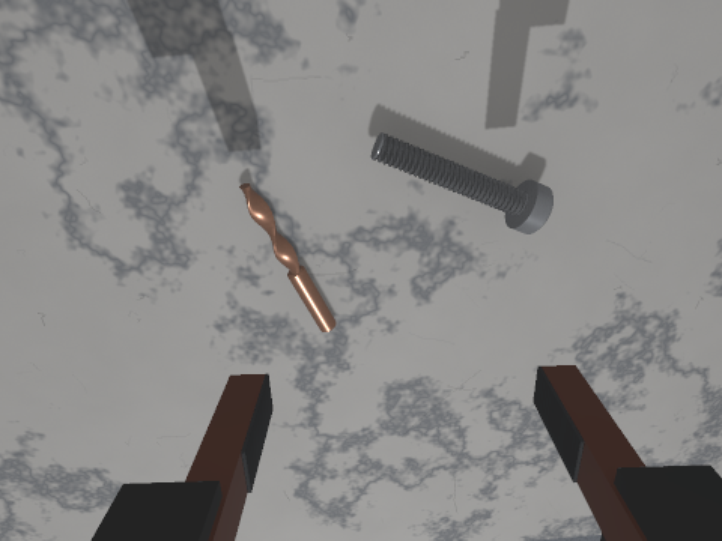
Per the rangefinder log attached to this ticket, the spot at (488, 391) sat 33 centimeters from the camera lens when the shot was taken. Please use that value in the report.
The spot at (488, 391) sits 33 centimeters from the camera.
